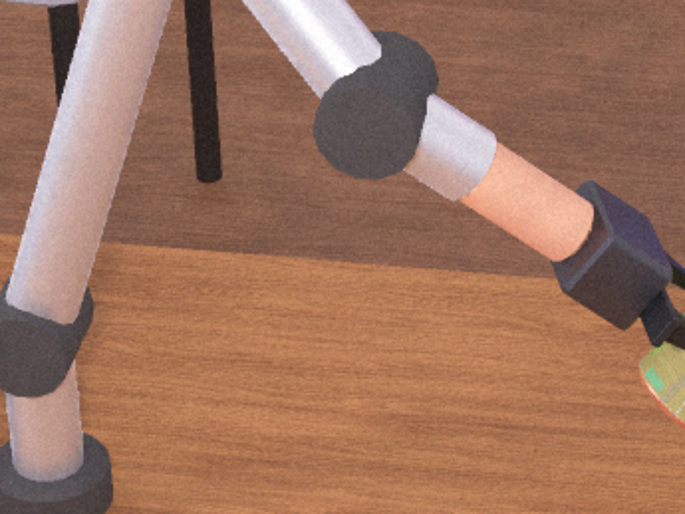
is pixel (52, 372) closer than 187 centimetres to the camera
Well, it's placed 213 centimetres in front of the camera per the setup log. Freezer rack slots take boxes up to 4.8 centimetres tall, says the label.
No.

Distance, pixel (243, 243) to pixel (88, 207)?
152 centimetres.

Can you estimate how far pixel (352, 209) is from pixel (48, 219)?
157 centimetres.

